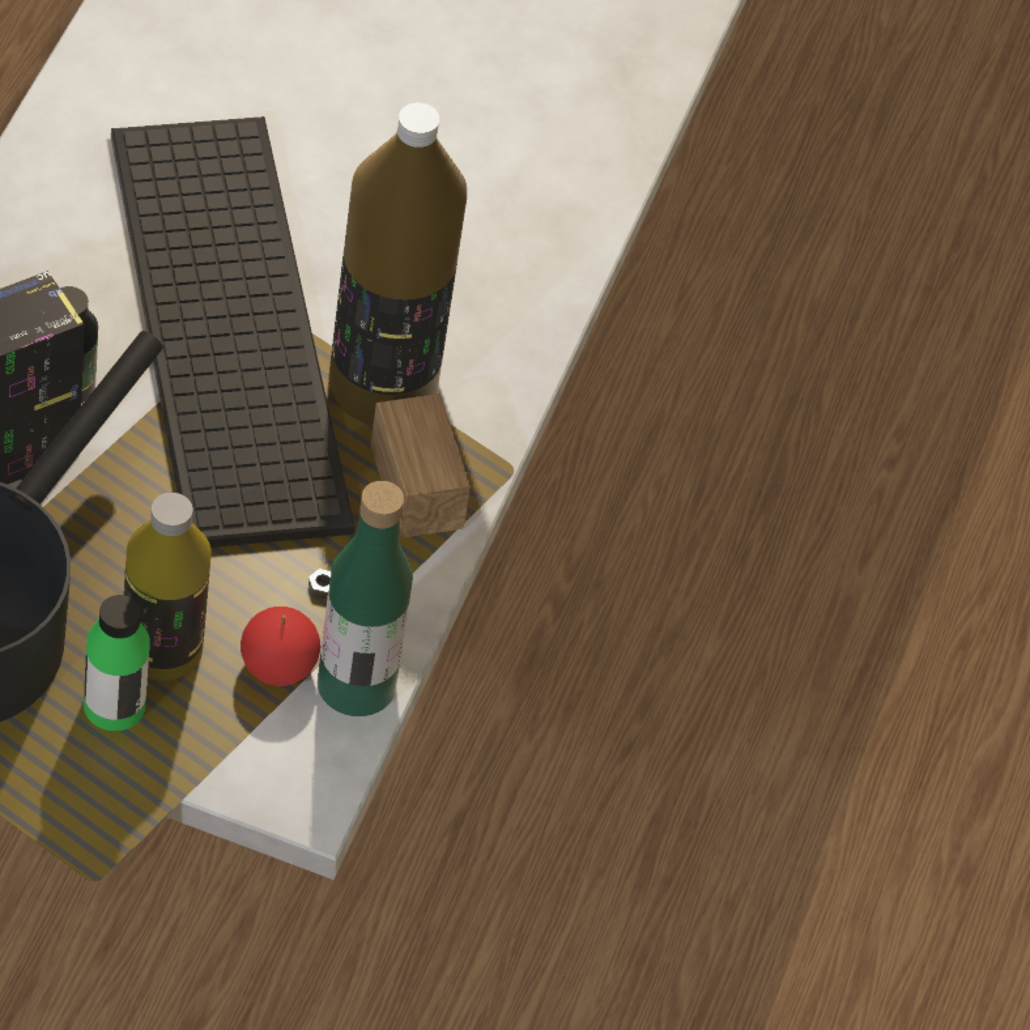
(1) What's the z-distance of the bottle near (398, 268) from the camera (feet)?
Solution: 10.3ft
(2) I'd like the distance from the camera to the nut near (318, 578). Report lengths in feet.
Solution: 10.4ft
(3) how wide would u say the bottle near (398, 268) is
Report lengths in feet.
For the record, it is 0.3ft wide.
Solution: 0.3ft
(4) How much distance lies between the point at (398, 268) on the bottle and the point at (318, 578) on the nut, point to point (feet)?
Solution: 0.9ft
